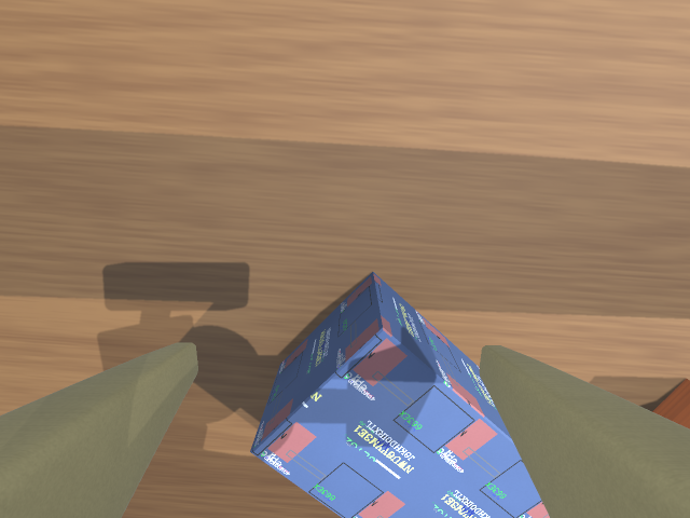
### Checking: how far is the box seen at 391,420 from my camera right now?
14.4 cm

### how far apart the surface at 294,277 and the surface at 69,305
13.7 cm

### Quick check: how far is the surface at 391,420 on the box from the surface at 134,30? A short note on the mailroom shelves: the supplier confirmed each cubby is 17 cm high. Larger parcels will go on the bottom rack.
21.3 cm

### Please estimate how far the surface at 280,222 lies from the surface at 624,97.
18.2 cm

